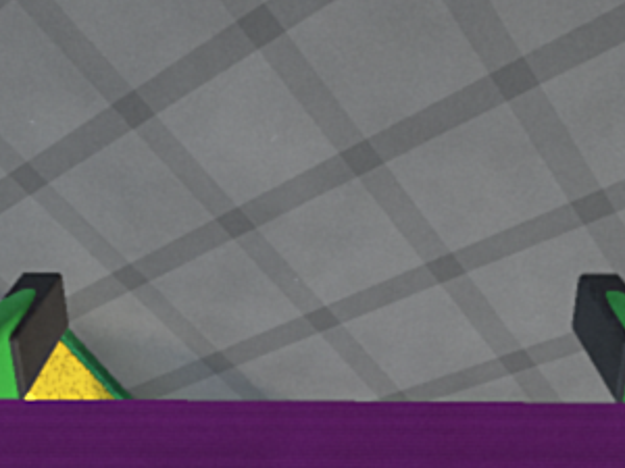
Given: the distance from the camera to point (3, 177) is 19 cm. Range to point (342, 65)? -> 15.8 cm
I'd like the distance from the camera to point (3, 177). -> 19 cm
